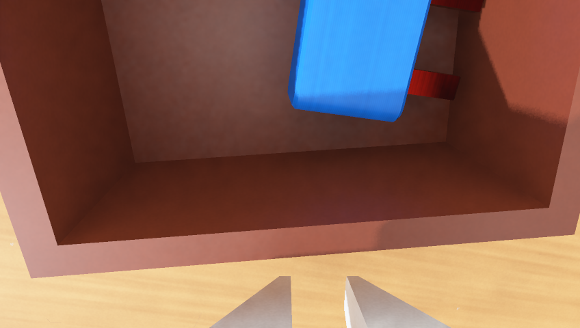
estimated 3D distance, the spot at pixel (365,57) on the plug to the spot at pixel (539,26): 1.4 in
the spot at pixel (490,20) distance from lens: 3.6 in
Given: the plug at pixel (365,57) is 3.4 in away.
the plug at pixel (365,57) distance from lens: 3.4 in
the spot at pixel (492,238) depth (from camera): 3.1 in
